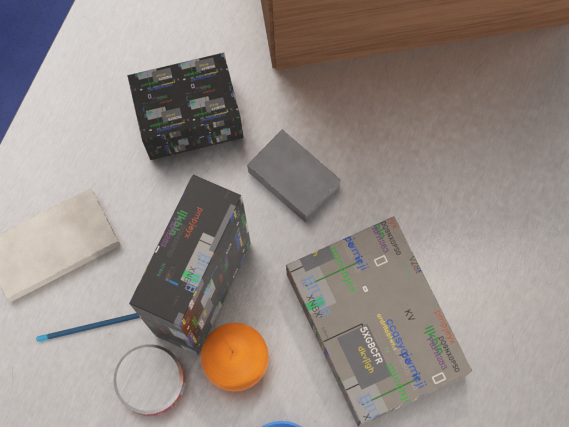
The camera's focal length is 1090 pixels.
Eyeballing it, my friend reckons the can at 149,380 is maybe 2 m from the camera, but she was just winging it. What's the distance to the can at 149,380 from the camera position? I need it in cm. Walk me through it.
True size: about 8.4 cm
Endpoints: (124, 405), (174, 355)
Apparent size = sqrt((174 - 124)^2 + (405 - 355)^2) = 71 px
Distance = focal length * true size / apparent size = 1090 * 8.4 / 71 = 129.0 cm
